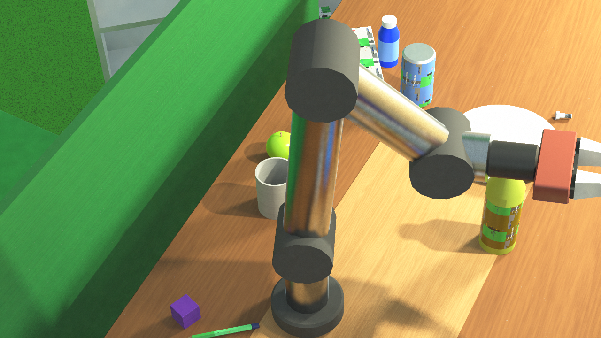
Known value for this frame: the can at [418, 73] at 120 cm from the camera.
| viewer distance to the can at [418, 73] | 120 cm. |
